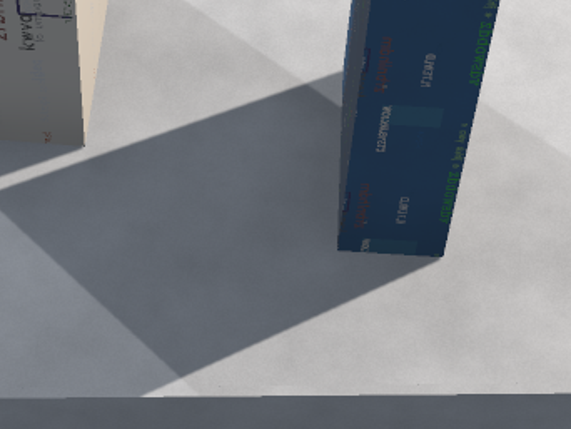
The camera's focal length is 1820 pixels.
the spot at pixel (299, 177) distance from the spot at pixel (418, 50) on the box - 0.12 metres.
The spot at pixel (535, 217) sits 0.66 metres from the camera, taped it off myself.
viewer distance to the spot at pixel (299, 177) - 0.67 metres.
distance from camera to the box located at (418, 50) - 0.56 metres.
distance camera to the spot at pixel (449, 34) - 0.55 metres.
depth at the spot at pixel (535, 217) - 0.66 metres.
